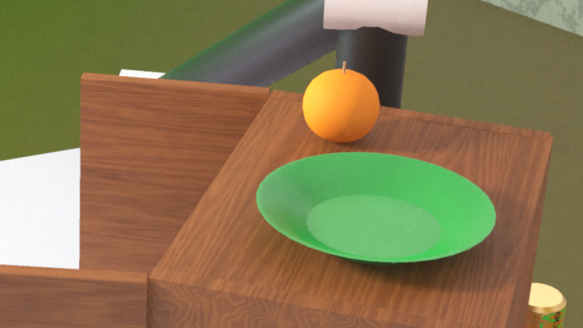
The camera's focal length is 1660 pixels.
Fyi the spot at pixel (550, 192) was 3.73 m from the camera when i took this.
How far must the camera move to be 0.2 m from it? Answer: 3.53 m
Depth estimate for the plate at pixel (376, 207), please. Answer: 1.31 m
